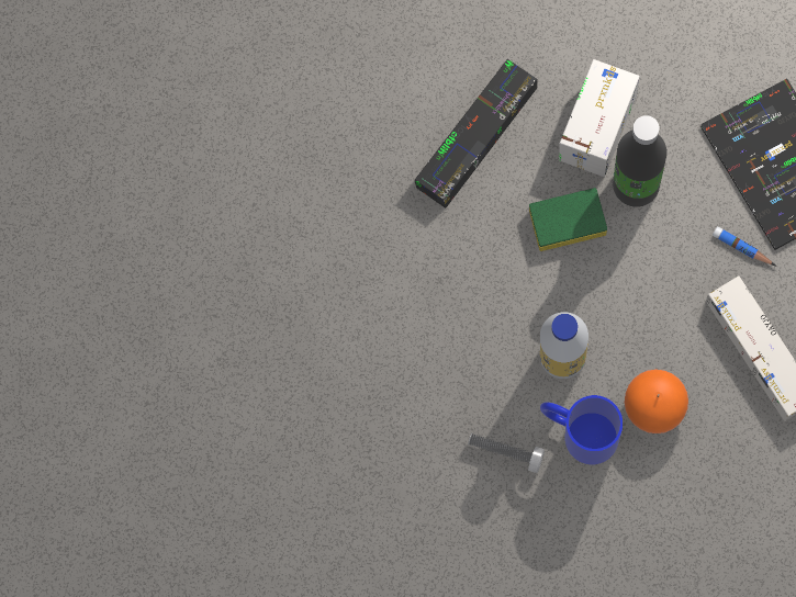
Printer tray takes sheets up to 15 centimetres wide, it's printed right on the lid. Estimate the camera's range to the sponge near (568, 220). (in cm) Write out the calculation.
Physical span ≈ 6.1 cm
Edge pixels: (562, 195), (573, 242)
Span in pixels = √((573 − 562)² + (242 − 195)²) = 48 px
Focal length ≈ 1910 px
Distance = focal length × physical span / span in pixels = 1910 × 6.1 / 48 = 242.7 cm
